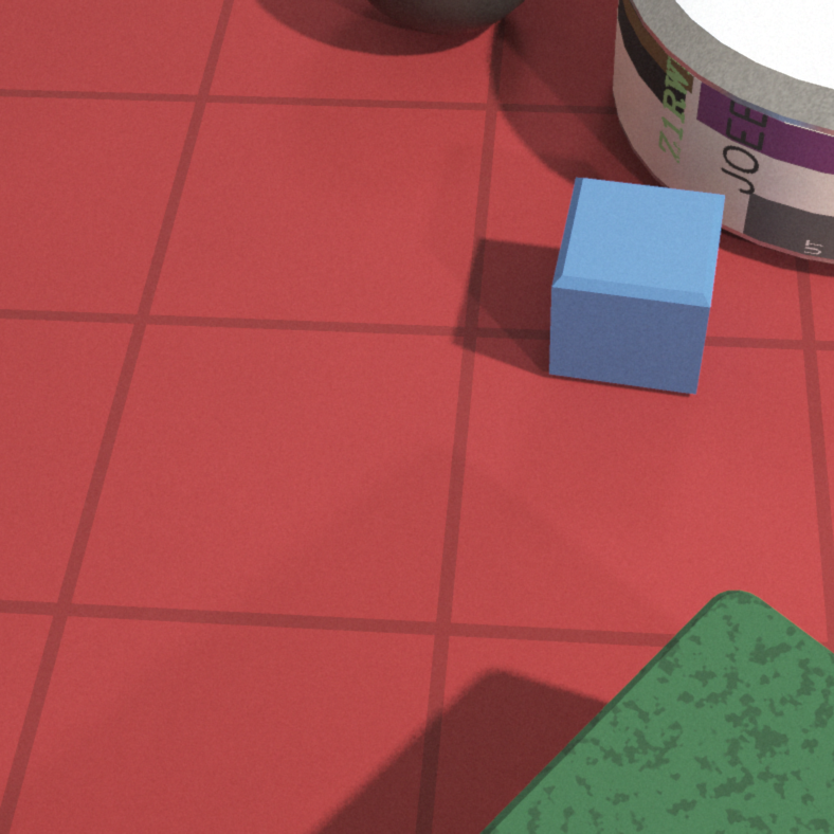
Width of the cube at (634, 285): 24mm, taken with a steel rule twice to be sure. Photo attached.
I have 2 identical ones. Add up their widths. That would be 48mm.
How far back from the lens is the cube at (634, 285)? Depth: 219mm.
